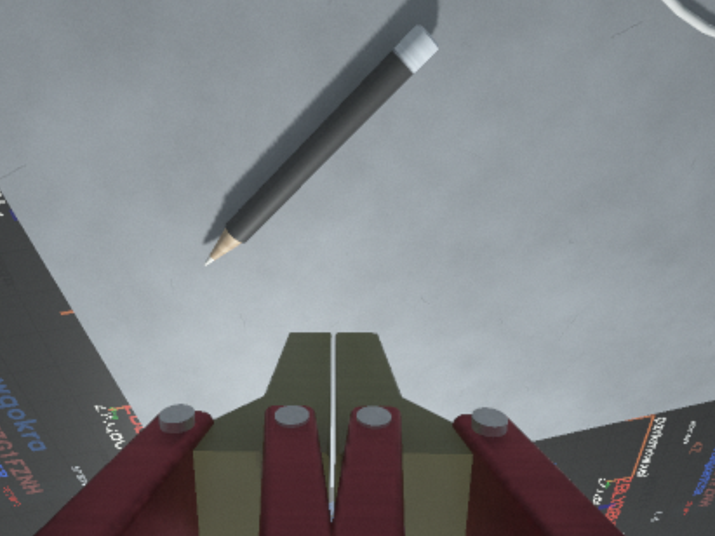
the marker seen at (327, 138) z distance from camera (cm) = 20.8
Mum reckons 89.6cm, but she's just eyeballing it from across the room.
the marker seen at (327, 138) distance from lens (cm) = 20.8
